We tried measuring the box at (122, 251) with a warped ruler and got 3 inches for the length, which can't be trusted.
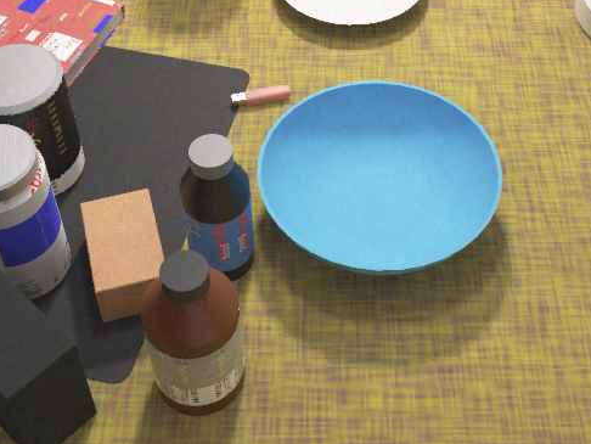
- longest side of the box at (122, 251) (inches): 4
